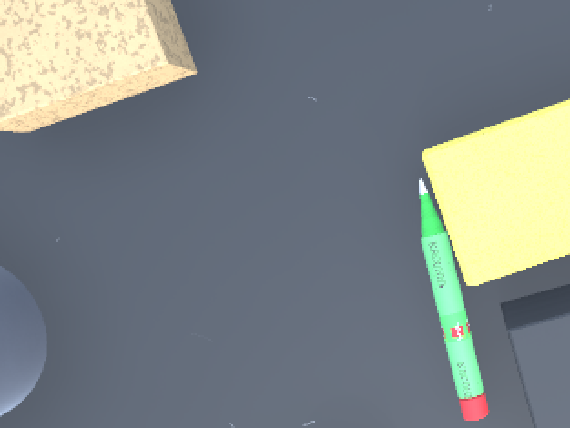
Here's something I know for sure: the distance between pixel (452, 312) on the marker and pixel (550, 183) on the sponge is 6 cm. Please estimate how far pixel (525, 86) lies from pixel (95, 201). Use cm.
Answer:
16.4
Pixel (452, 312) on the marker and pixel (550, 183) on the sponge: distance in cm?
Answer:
6
